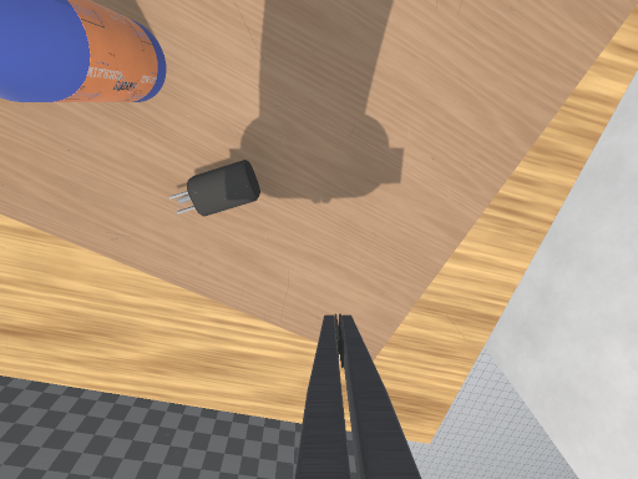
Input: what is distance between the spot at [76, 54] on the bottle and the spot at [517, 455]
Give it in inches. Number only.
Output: 77.6
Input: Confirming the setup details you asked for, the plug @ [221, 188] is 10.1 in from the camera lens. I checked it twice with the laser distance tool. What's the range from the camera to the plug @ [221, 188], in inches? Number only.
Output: 10.1
